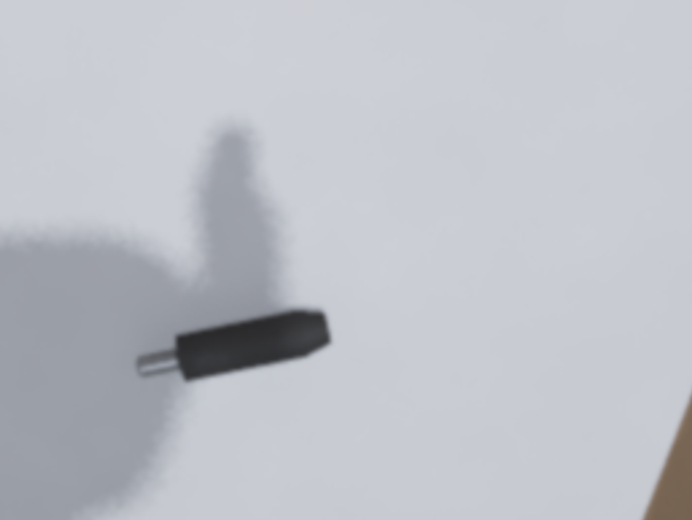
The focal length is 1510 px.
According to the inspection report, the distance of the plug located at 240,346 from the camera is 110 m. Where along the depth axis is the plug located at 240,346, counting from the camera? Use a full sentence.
About 0.367 m, going by the photo. Is 110 m a typo?
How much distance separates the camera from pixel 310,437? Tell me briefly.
Its depth is about 0.393 m.
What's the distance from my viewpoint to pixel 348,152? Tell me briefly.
Approximately 0.36 m.
